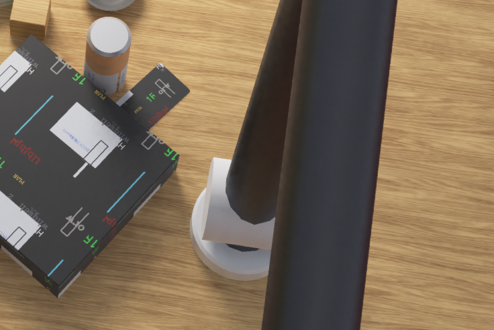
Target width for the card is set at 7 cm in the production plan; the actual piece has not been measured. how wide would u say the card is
5 cm
